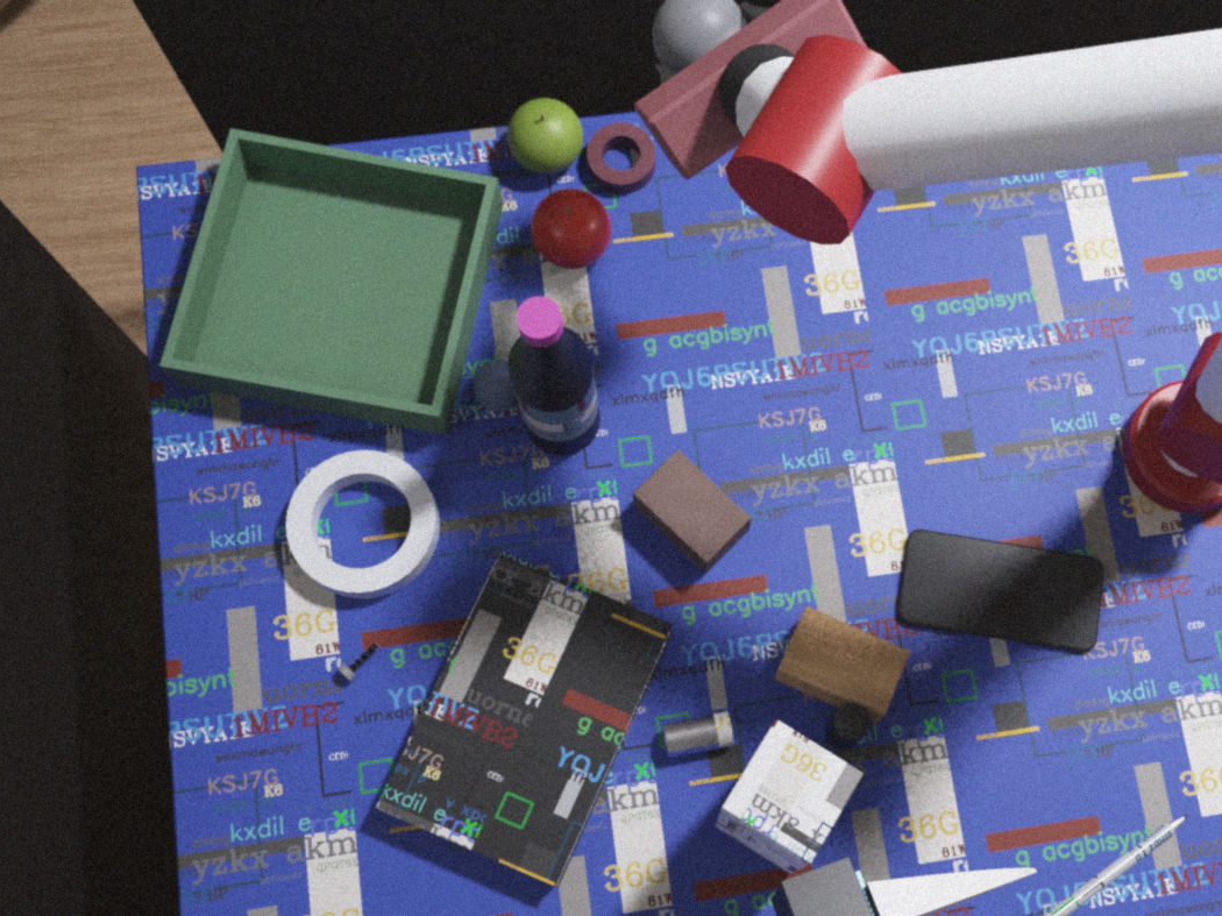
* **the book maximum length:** 21 cm
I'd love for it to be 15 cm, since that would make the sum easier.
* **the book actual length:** 21 cm
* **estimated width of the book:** 15 cm
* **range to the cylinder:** 119 cm
